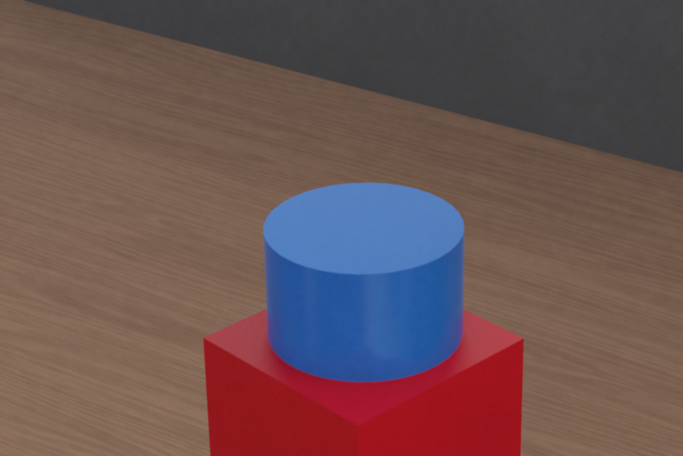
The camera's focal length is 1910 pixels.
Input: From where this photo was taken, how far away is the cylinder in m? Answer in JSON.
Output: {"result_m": 0.37}
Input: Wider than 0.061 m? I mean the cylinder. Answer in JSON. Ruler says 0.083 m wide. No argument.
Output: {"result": true}
